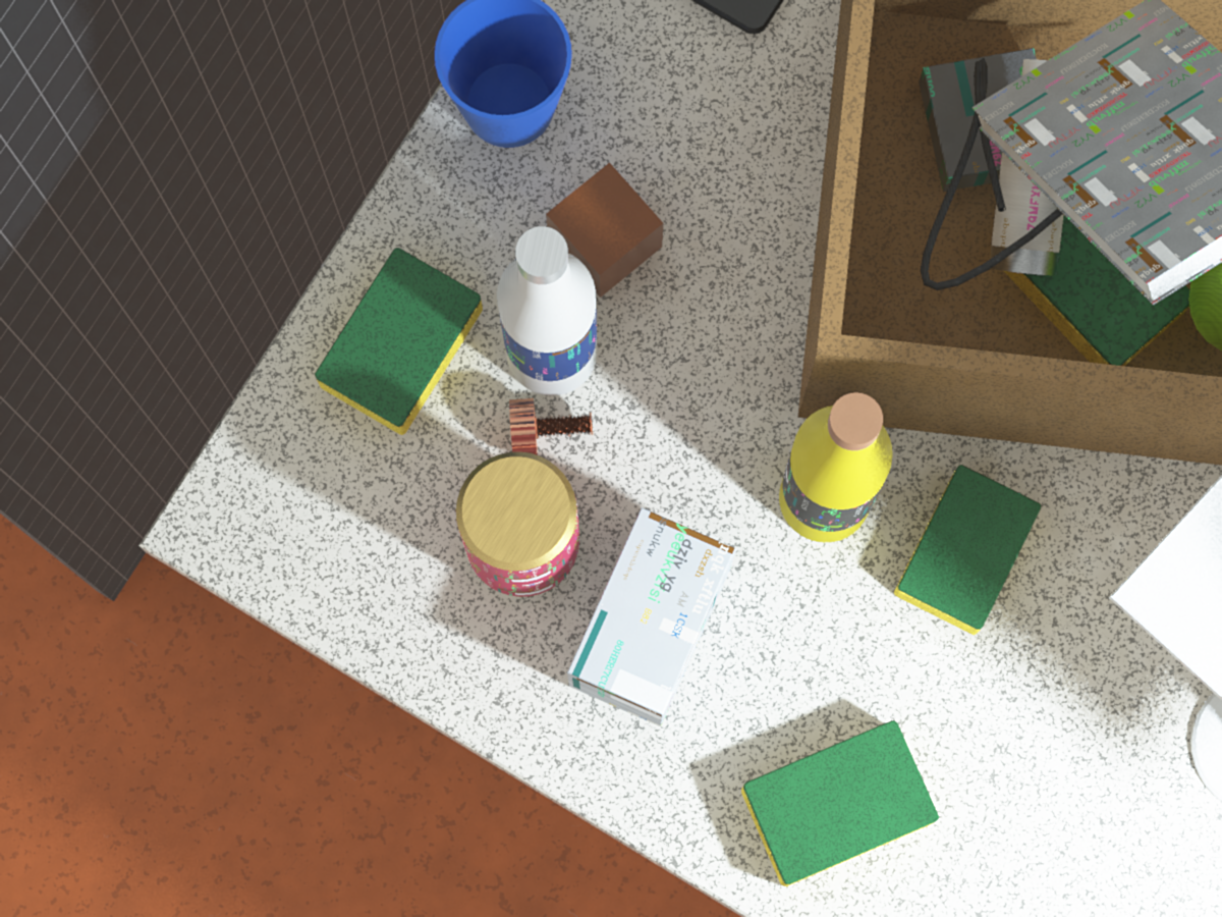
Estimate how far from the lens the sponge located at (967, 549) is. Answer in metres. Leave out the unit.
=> 1.66
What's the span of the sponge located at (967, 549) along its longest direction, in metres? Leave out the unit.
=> 0.1
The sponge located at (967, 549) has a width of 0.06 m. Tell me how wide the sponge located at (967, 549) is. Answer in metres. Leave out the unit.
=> 0.06
